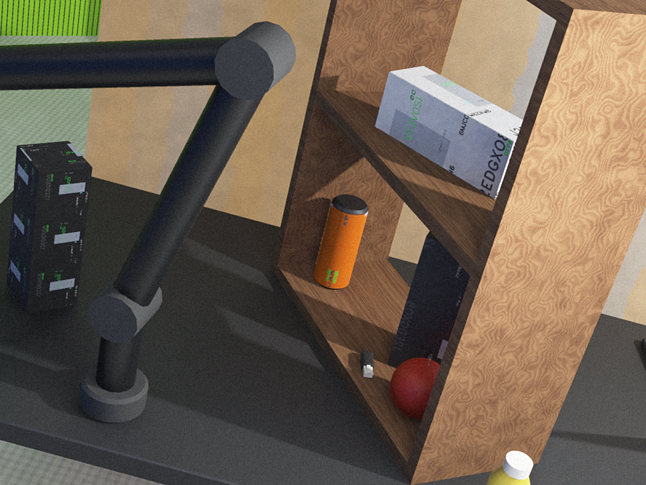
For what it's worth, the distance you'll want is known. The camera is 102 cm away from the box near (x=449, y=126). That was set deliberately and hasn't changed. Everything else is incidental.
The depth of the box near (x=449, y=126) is 102 cm.
